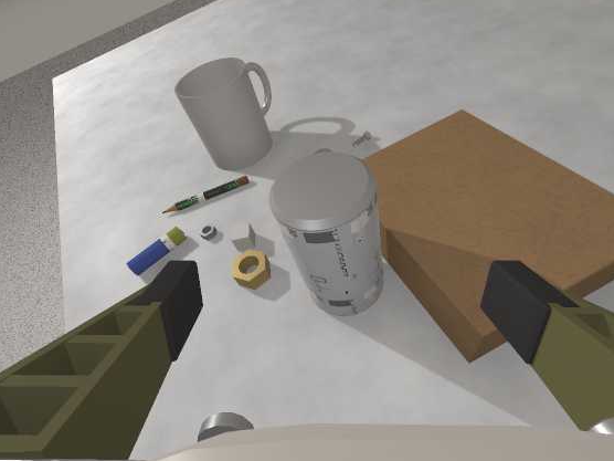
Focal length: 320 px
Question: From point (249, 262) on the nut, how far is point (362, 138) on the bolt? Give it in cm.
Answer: About 20.7 cm

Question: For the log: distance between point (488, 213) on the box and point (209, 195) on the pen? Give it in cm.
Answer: About 29.9 cm

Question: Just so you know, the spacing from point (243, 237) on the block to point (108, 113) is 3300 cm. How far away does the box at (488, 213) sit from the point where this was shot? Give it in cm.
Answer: About 23.8 cm

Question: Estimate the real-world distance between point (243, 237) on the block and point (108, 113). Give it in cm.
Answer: It looks closer to 52.3 cm, so I'd double-check that 3300 cm.

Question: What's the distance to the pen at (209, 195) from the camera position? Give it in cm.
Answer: About 39.6 cm

